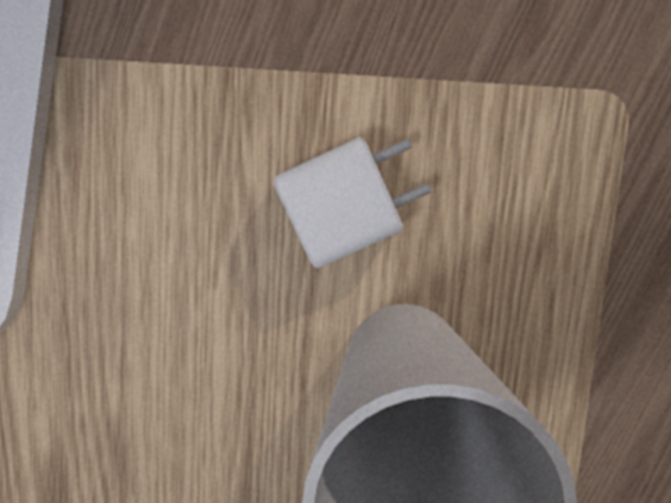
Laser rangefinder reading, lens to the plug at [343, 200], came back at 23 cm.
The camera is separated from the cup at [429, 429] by 24.5 cm.
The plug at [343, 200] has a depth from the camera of 23 cm.
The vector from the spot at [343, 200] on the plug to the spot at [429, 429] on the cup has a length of 9.6 cm.
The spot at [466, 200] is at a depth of 25.2 cm.
